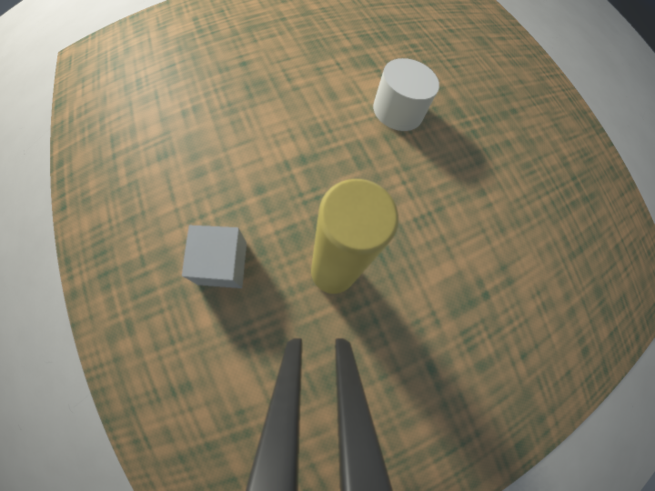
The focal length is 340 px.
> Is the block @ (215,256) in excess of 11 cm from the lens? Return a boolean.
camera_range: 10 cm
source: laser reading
False
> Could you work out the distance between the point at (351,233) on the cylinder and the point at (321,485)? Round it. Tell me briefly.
Straight line: 9 cm.
